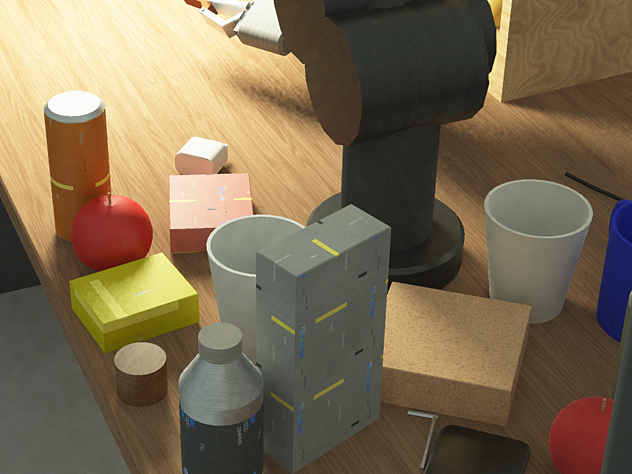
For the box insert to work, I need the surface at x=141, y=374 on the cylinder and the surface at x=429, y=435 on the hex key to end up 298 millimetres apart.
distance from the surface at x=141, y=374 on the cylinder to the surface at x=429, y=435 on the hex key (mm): 226
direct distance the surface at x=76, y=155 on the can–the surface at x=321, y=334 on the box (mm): 346
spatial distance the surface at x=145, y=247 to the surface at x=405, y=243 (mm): 226
